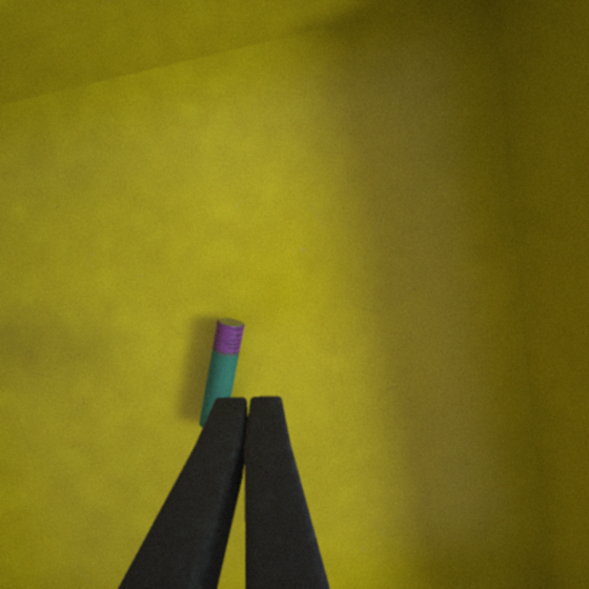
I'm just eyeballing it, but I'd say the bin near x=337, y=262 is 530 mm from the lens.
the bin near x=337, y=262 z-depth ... 155 mm
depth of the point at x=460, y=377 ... 164 mm
